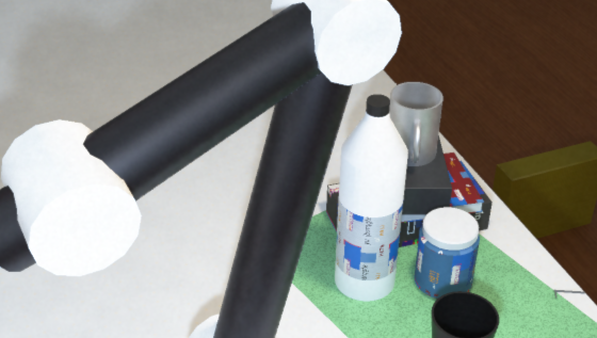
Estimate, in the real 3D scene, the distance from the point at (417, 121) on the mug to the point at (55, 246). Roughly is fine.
about 28 in
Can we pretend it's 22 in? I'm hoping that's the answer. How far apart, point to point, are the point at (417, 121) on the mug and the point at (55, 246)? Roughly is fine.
about 28 in
